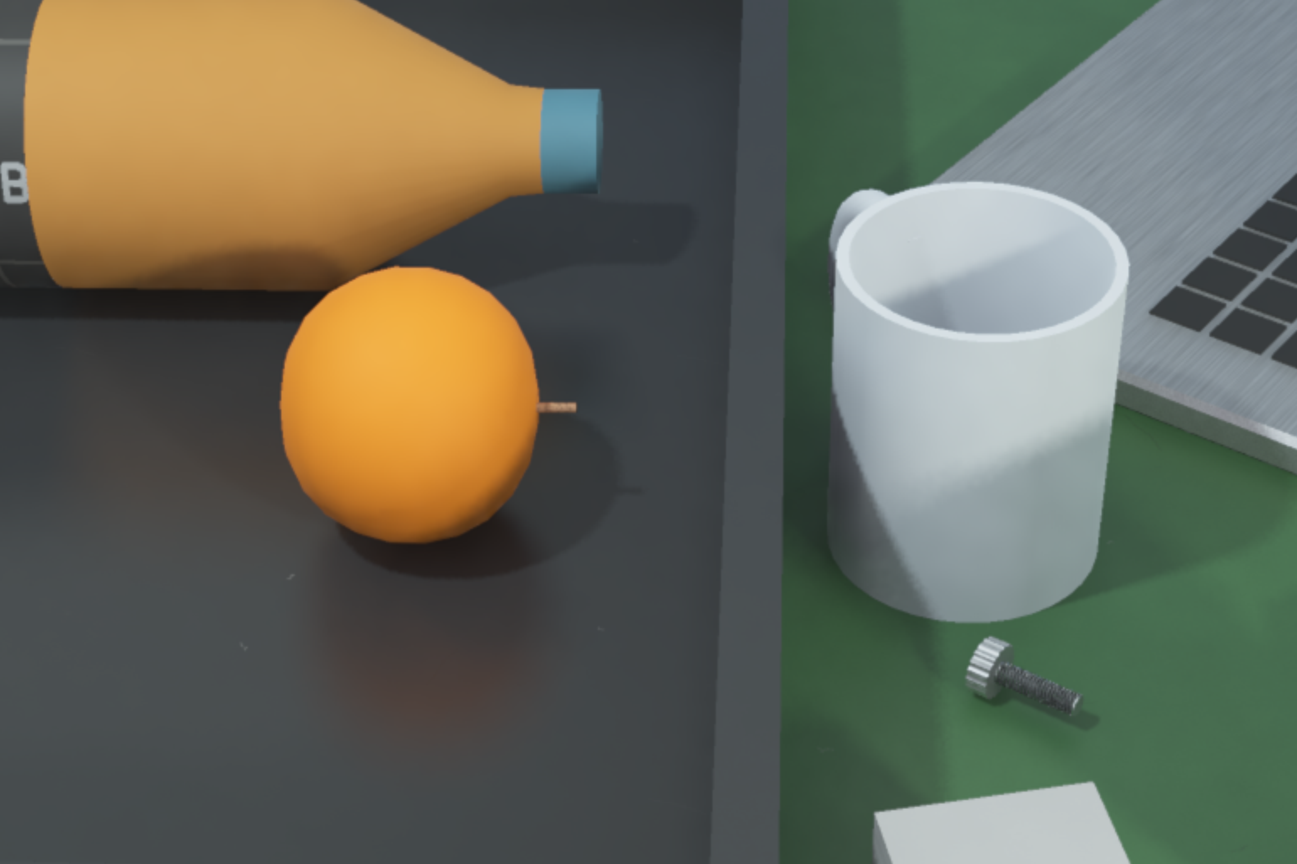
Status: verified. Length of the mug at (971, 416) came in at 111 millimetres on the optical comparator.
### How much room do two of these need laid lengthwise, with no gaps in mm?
222

